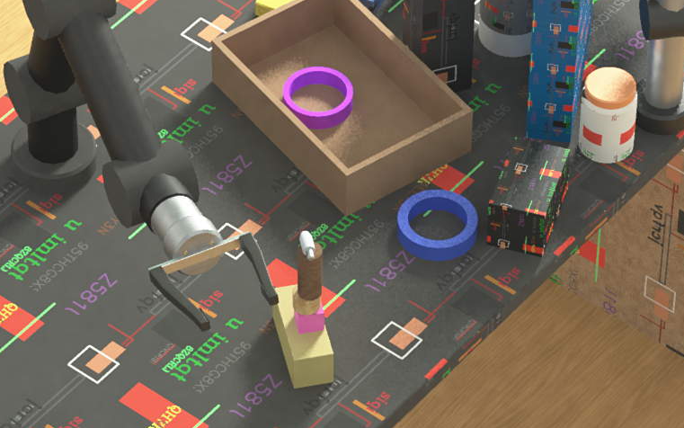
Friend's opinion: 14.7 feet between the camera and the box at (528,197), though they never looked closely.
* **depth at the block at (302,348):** 17 feet
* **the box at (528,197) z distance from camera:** 17.5 feet
